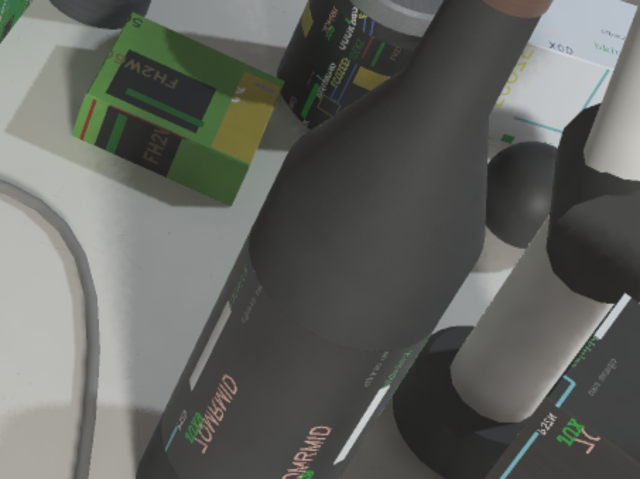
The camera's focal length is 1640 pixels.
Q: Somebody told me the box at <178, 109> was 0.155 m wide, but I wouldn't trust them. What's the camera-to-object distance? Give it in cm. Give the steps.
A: Real size: about 8.5 cm
Edge pixels: (98, 72), (258, 143)
Apparent size = sqrt((258 - 98)^2 + (143 - 72)^2) = 175 px
Distance from the camera = focal length * real size / apparent size = 1640 * 8.5 / 175 = 79.7 cm
